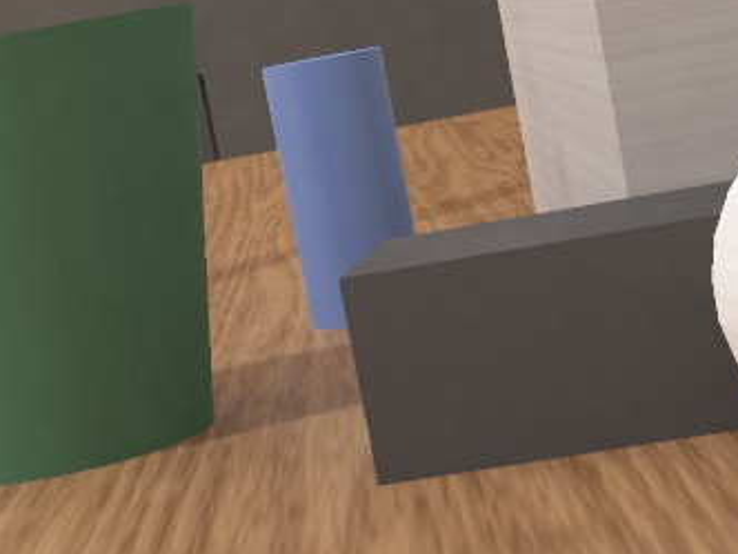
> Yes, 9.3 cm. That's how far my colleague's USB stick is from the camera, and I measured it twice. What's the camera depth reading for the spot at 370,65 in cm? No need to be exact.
59 cm
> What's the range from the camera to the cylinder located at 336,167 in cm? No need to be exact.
59 cm
